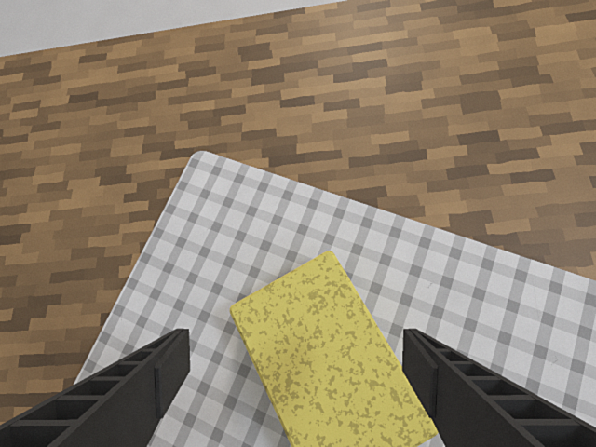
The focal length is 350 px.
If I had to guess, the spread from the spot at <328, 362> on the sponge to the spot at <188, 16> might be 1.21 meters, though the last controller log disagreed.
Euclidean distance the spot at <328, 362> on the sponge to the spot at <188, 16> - 1.38 meters
